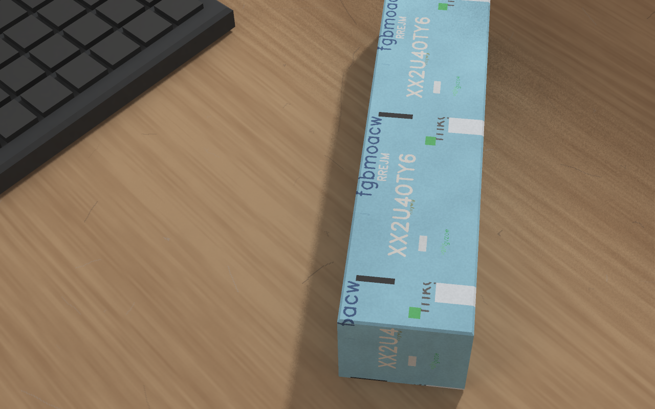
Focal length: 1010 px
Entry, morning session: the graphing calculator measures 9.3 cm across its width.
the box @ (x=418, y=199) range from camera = 36 cm.
